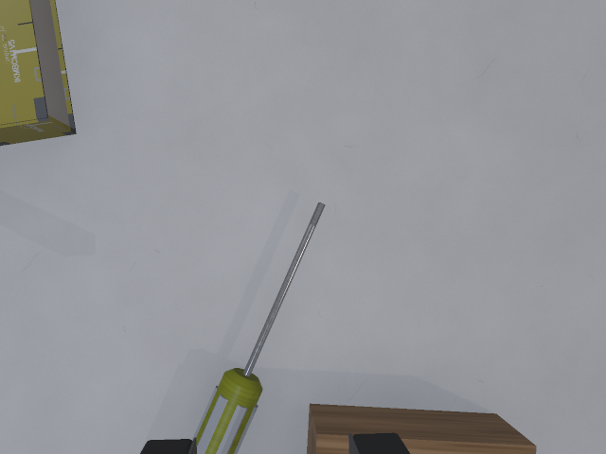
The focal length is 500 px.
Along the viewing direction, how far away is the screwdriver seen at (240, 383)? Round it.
Its depth is about 8in.
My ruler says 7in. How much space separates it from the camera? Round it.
7in, going by the figure you gave.
